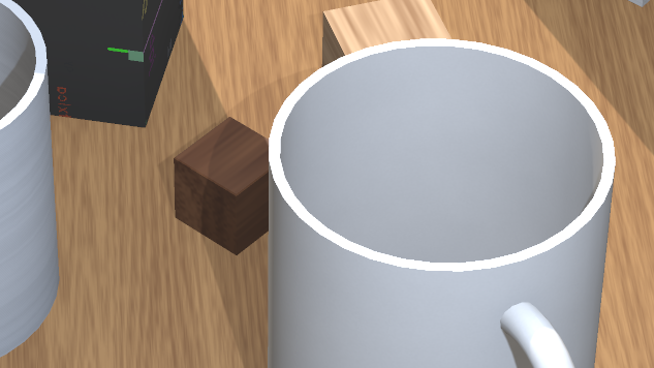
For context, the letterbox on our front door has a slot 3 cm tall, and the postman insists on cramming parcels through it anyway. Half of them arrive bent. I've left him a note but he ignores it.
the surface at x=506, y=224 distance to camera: 90.5 cm
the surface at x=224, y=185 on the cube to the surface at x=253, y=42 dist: 9.8 cm
